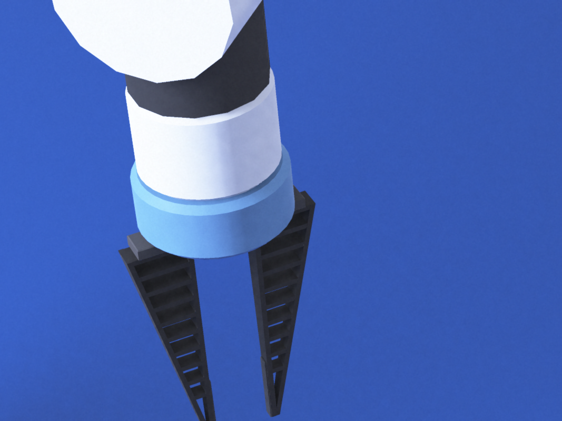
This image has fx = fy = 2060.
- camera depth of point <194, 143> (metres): 0.915
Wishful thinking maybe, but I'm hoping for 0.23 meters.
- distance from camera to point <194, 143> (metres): 0.915
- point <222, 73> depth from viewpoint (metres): 0.899
